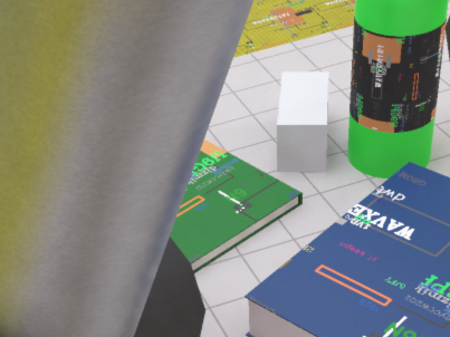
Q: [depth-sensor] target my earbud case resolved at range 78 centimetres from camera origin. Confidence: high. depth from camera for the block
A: Approximately 72.3 centimetres
